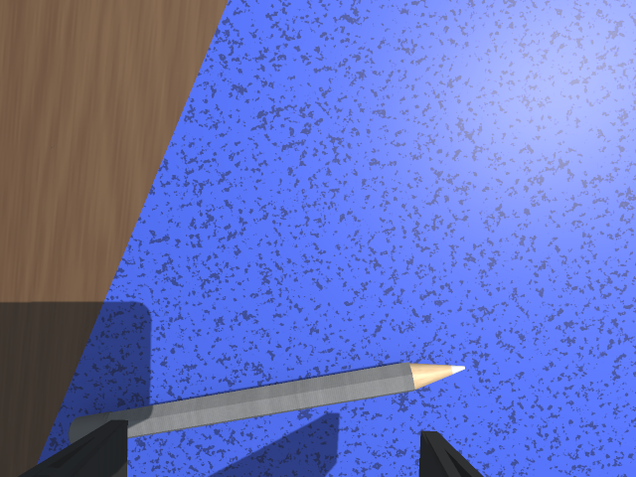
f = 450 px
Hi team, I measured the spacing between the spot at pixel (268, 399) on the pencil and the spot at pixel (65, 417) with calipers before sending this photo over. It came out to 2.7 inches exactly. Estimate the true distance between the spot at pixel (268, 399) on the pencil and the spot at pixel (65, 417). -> 2.7 inches, as you mentioned.
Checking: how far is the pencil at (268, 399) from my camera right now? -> Depth: 5.2 inches.
